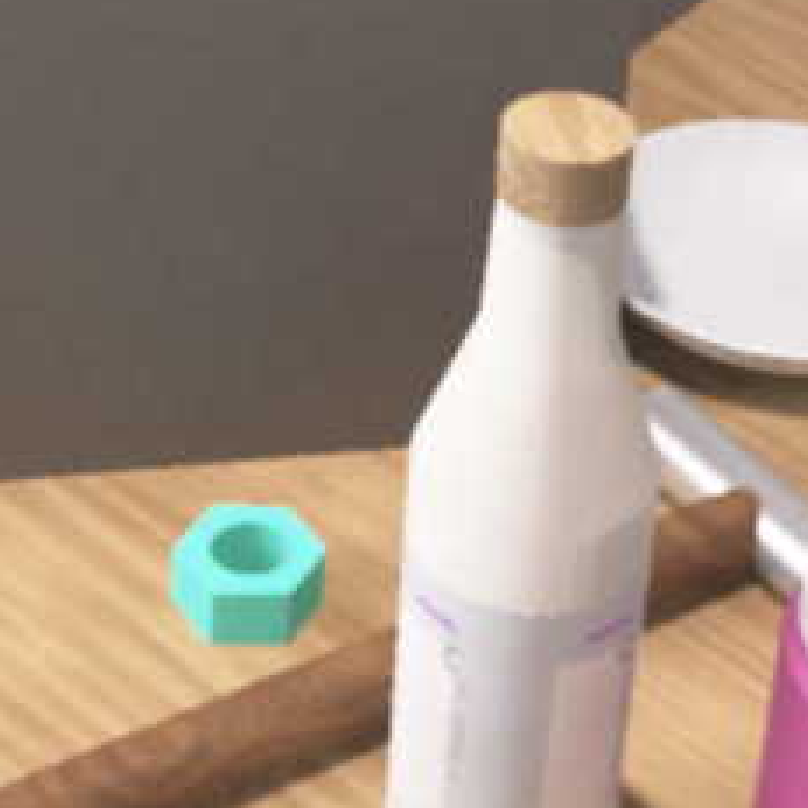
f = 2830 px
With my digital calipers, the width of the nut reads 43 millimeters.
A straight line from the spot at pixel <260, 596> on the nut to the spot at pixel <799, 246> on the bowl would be 285 millimeters long.
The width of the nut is 43 millimeters.
